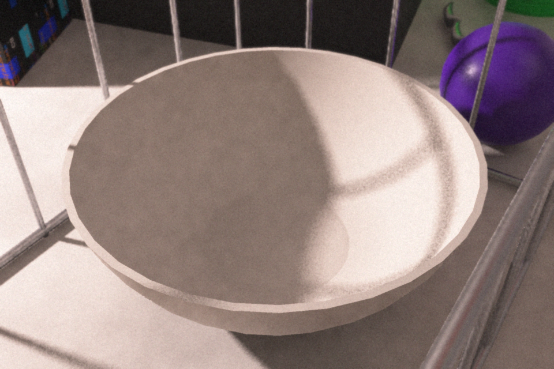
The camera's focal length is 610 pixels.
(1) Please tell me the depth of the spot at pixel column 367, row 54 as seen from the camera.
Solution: About 405 mm
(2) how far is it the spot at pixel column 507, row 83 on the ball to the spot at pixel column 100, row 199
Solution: About 203 mm
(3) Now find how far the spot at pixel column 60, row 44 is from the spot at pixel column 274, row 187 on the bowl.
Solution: About 229 mm
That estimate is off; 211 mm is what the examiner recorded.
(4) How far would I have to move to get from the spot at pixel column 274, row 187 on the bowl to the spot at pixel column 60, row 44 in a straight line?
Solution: 211 mm
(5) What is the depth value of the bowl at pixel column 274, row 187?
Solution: About 288 mm
